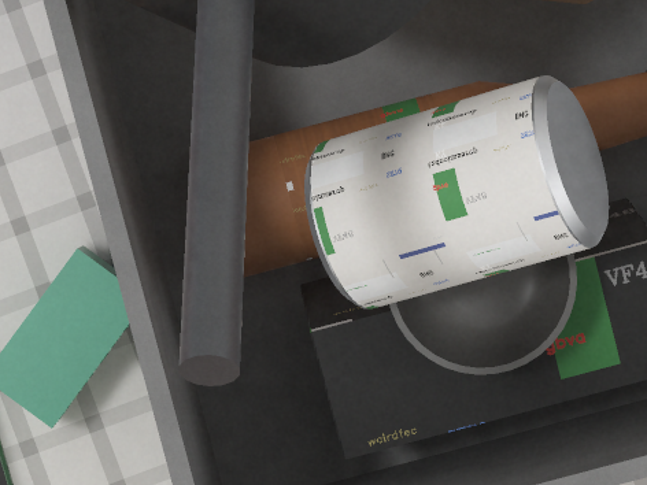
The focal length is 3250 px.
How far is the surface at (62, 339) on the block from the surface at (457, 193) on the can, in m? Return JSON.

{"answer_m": 0.25}

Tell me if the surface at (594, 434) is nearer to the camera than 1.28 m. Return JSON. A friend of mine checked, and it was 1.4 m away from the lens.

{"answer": false}

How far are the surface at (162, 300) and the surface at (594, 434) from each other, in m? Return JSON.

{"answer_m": 0.19}

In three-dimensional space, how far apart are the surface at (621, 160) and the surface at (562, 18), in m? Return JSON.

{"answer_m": 0.07}

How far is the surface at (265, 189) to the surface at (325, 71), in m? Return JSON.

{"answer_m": 0.08}

